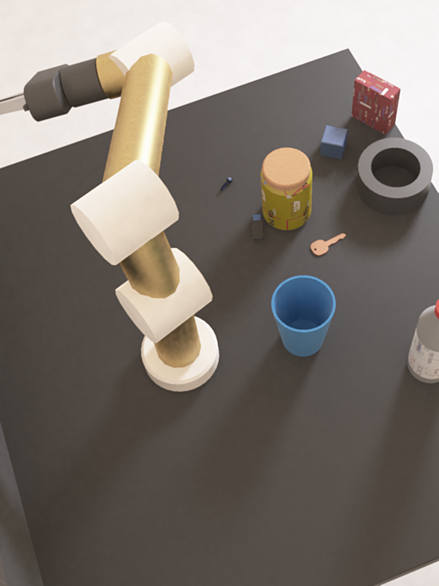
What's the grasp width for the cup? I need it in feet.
0.3
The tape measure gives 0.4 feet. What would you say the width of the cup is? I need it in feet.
0.4
